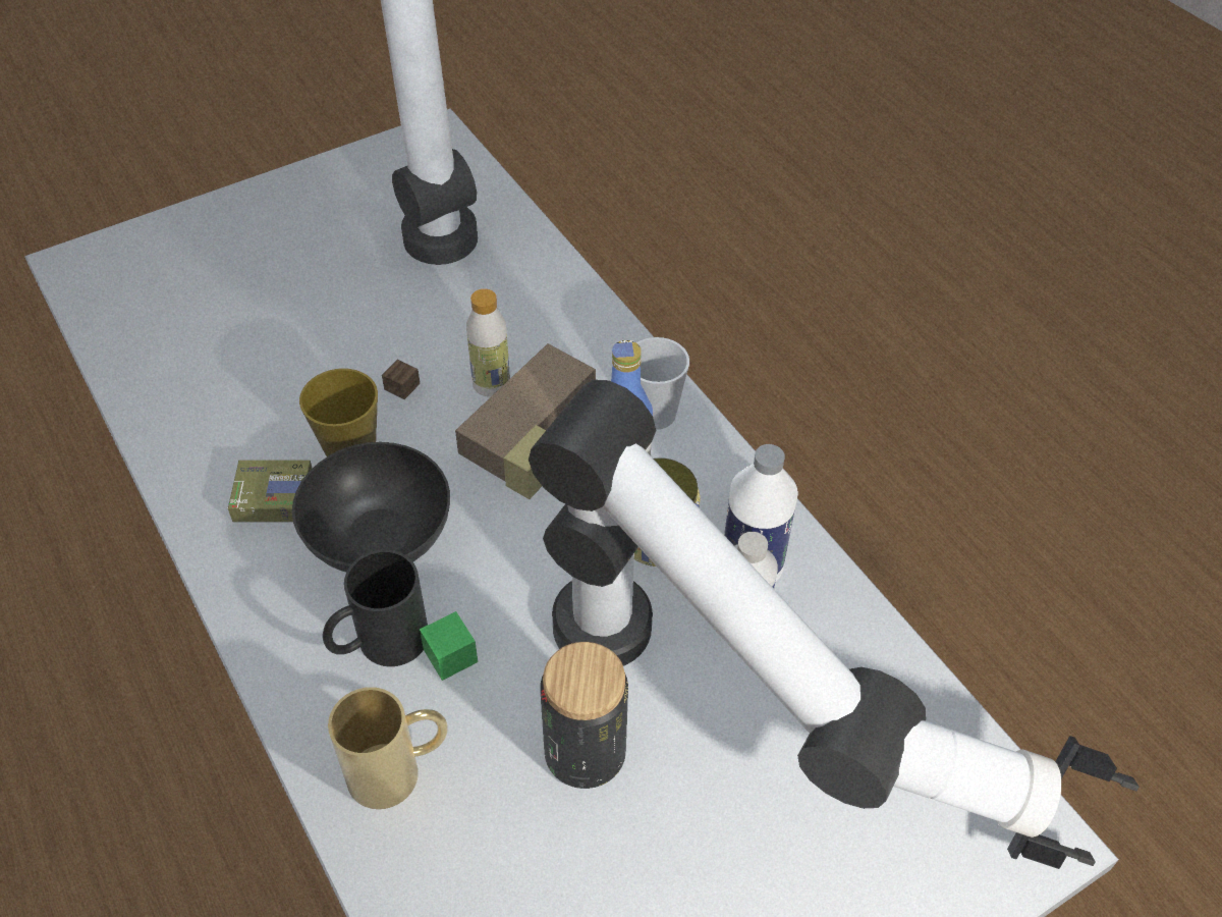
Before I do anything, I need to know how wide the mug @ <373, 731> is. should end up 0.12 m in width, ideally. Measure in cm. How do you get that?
Depth ≈ 121.8 cm
Edges: (328, 722), (416, 766)
Size in pixels = √((416 − 328)² + (766 − 722)²) = 98 px
Focal length ≈ 1290 px
Real size = depth × size in pixels ÷ focal length = 121.8 × 98 ÷ 1290 = 9.3 cm
